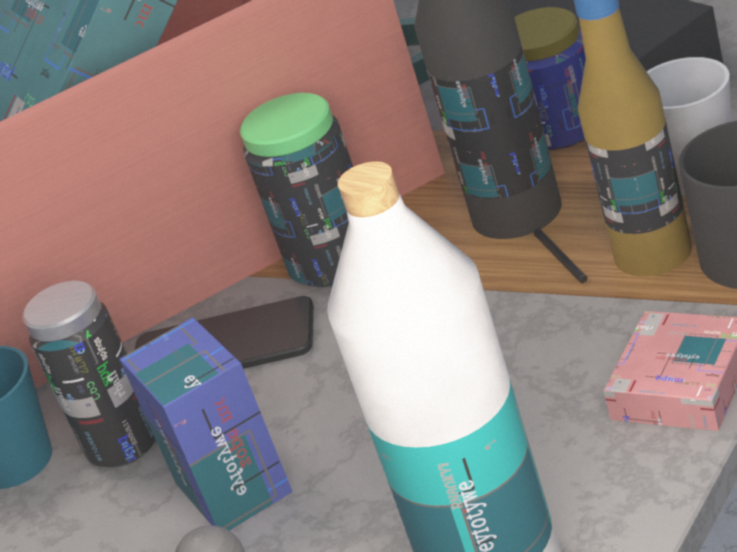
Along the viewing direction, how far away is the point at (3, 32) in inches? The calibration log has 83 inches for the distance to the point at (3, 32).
83 inches

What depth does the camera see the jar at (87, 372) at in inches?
65 inches

